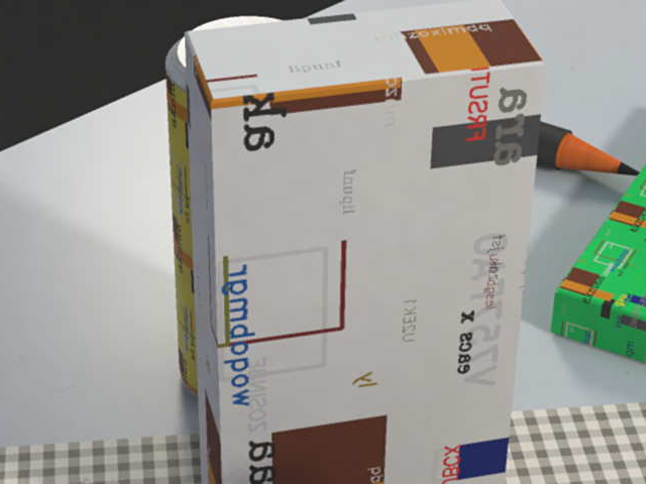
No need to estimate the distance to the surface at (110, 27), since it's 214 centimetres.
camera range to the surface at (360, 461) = 54 centimetres.
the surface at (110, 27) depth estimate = 214 centimetres.
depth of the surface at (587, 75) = 82 centimetres.
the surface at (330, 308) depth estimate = 50 centimetres.
